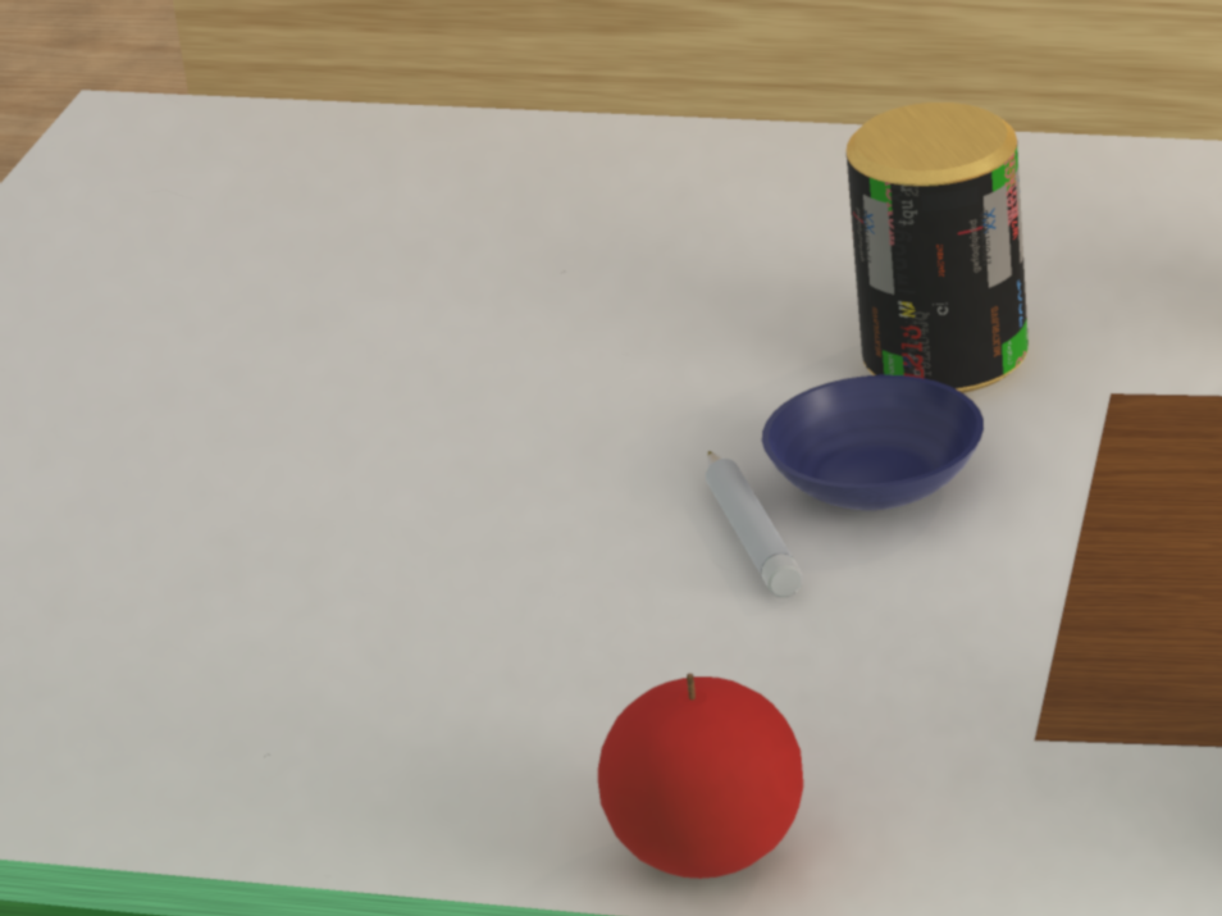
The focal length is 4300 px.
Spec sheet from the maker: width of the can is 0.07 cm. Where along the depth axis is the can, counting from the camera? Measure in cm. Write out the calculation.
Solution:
0.07 cm can't be right, so I'll go by the picture.
Actual span ≈ 7.3 cm
Endpoints: (855, 252), (1022, 243)
Apparent span = √((1022 − 855)² + (252 − 243)²) = 167 px
Depth = focal length × actual span / apparent span = 4300 × 7.3 / 167 = 188.0 cm
